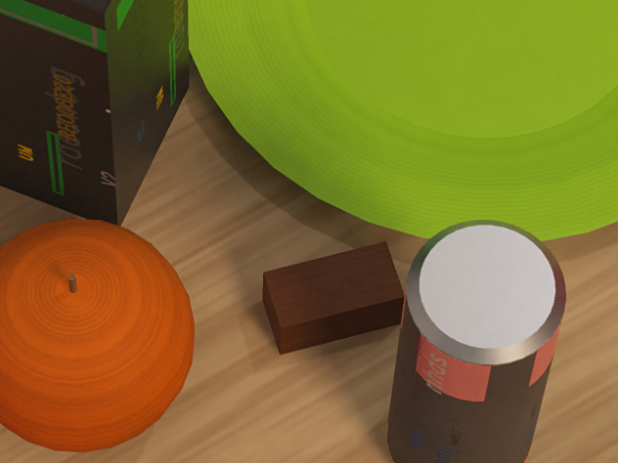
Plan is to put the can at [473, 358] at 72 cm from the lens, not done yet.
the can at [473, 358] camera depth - 100.3 cm
